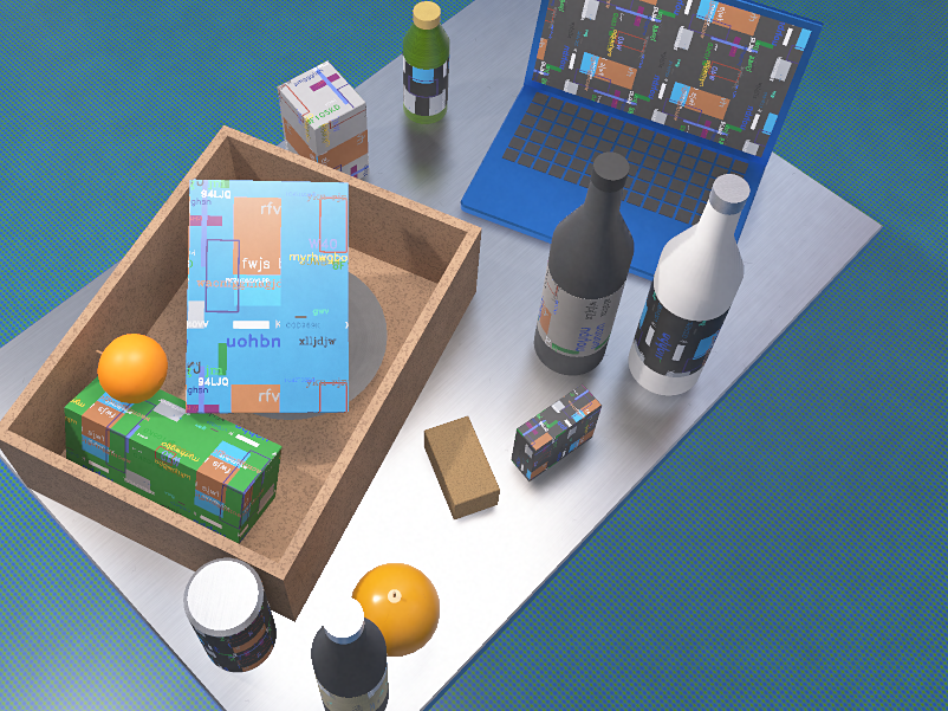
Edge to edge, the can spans 6 cm.
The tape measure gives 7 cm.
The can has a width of 7 cm.
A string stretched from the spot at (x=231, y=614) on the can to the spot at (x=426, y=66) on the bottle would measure 73 cm.
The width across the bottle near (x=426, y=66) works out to 6 cm.
